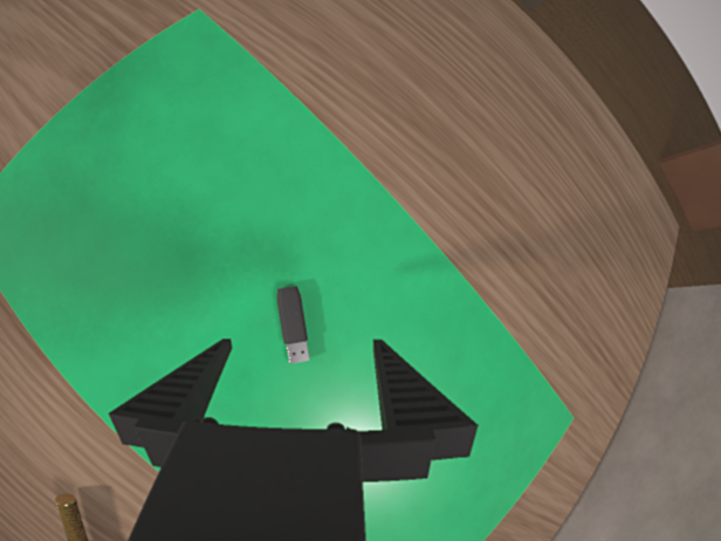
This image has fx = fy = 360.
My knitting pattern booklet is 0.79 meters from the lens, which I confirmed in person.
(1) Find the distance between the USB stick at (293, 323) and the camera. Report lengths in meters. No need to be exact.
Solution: 0.21 meters
